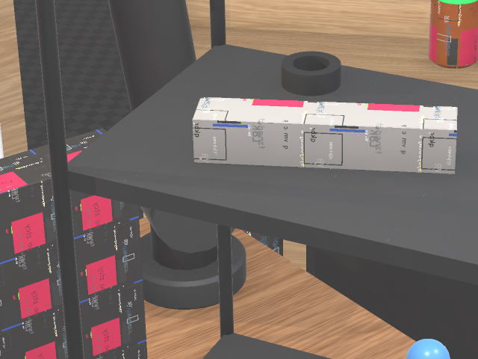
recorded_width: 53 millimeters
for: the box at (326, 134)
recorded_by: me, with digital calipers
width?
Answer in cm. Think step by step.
Actual span ≈ 5.3 cm (your figure)
No estimate is needed, so the answer is 5.3 cm.
